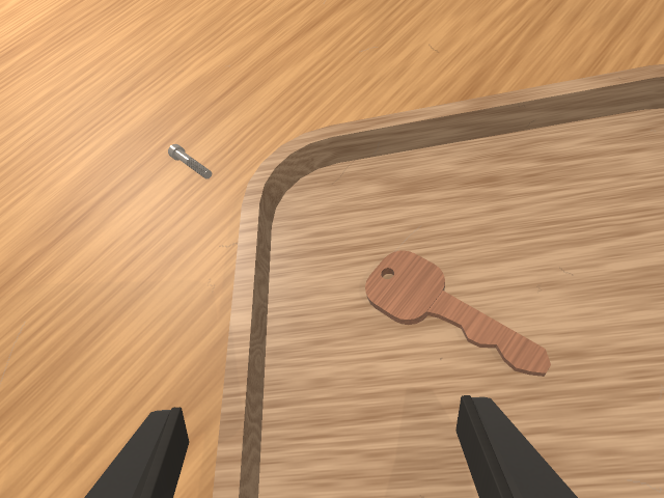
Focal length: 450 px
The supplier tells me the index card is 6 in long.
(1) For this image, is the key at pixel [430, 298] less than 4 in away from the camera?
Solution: no
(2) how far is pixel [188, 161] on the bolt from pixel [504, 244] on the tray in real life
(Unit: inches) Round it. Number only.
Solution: 5
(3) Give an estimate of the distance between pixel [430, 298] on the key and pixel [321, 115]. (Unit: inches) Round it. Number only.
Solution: 4
